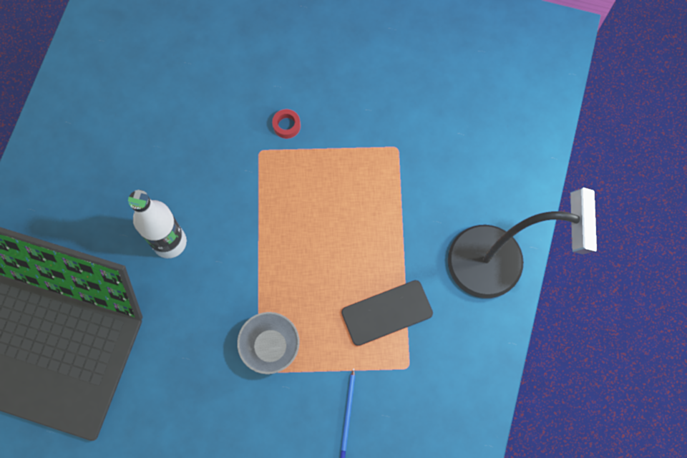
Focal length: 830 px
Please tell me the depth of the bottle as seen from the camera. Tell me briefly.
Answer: The depth is 1.3m.
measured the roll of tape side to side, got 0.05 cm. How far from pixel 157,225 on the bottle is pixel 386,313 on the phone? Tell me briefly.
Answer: About 0.41m.
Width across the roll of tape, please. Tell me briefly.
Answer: 0.05 cm can't be right. It looks like about 0.05m.
